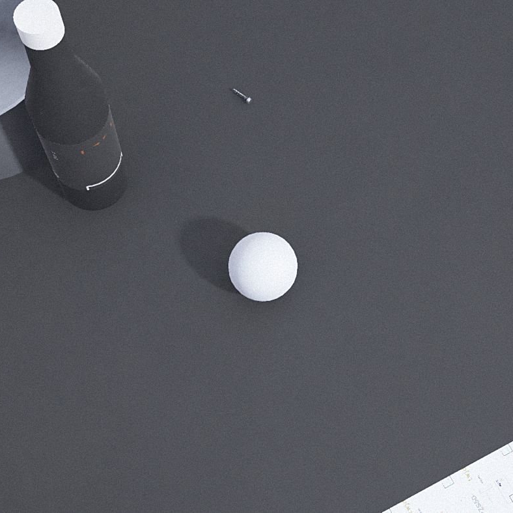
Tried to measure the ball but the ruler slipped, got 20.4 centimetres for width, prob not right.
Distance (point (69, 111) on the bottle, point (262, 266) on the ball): 19 centimetres
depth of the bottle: 63 centimetres
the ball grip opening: 5.5 centimetres
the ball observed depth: 68.6 centimetres
